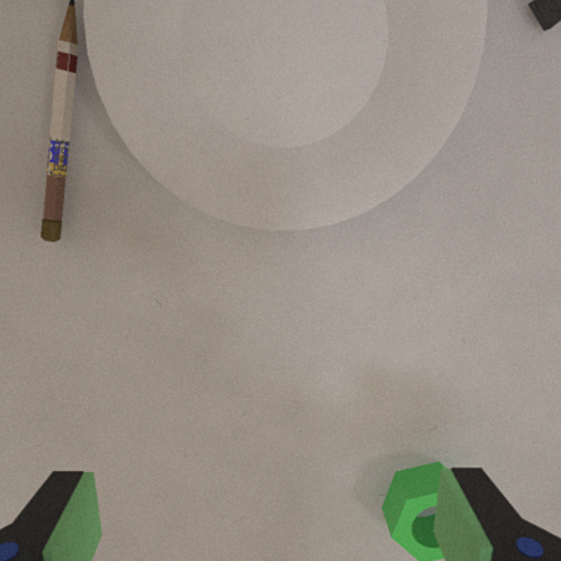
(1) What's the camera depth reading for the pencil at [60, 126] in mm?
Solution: Close to 190 mm.
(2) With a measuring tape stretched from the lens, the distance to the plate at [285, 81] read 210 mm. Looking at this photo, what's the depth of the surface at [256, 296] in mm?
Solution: 241 mm.
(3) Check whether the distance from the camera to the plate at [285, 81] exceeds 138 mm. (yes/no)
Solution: yes
